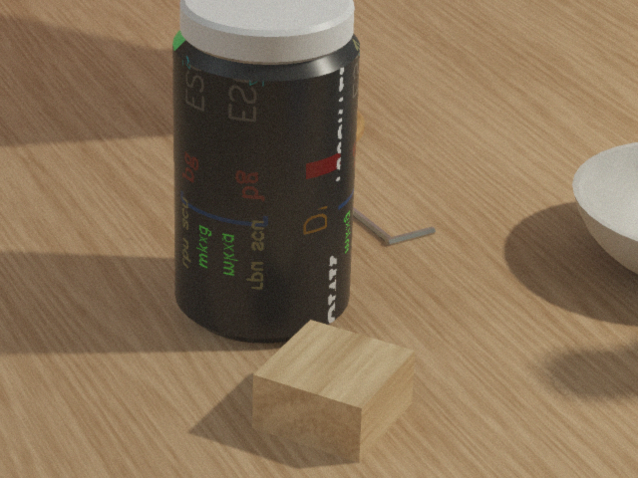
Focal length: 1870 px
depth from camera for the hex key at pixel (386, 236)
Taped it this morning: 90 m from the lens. 90 m can't be right. It looks like about 90 centimetres.
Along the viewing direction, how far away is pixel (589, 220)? 86 centimetres
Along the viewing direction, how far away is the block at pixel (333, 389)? 74 centimetres
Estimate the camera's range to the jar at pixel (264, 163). 77 centimetres
